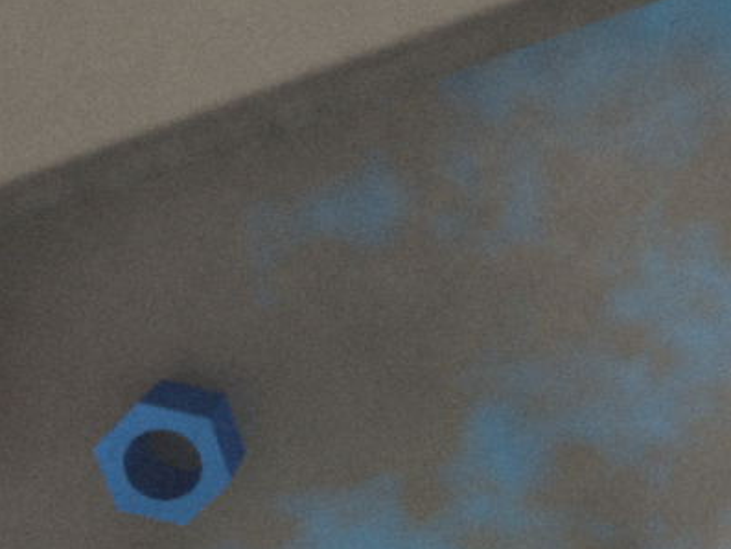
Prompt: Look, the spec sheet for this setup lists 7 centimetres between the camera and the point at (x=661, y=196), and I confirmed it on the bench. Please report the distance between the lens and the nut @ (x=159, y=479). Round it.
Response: 8 centimetres

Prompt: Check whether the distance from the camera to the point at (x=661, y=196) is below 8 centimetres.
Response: yes

